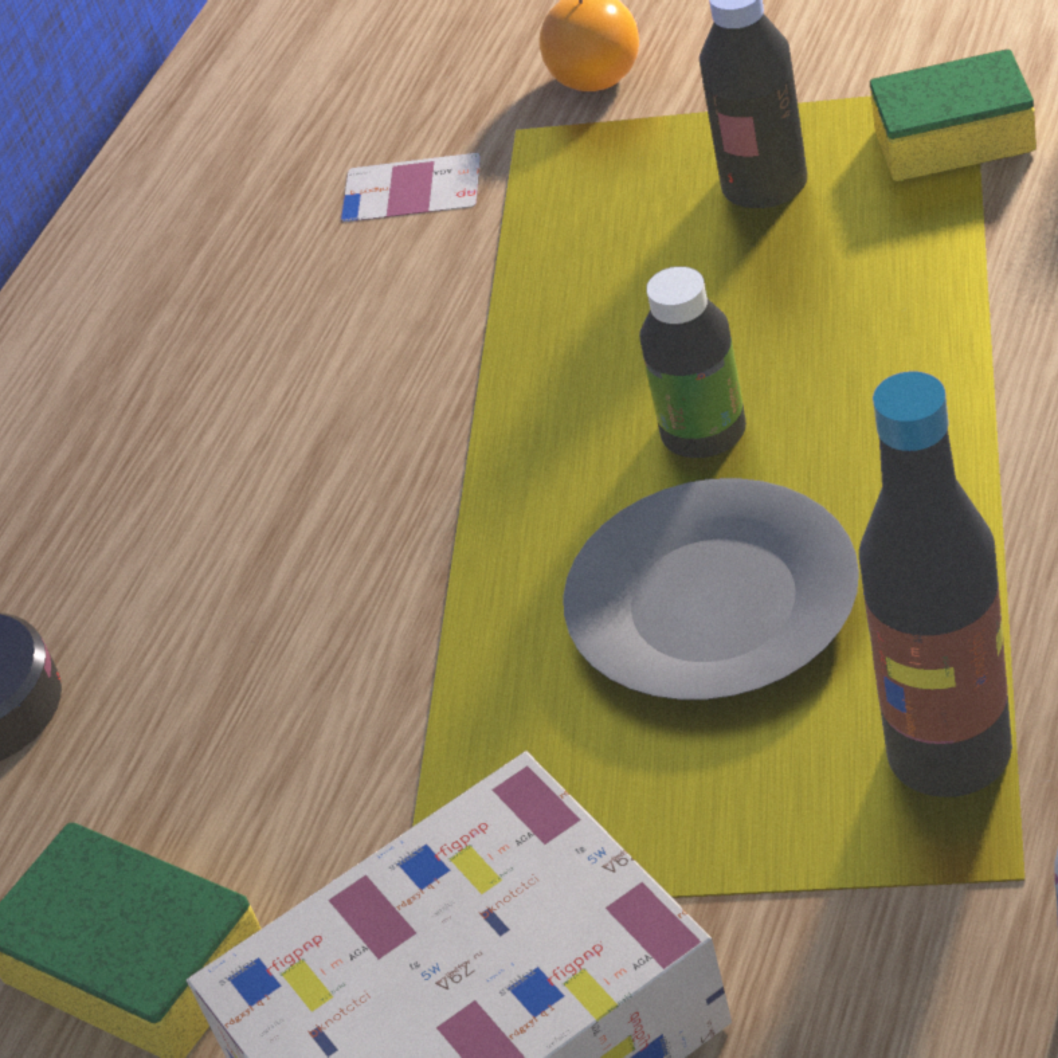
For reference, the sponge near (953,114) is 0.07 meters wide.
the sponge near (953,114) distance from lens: 1.6 meters.
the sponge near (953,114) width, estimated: 0.07 meters.
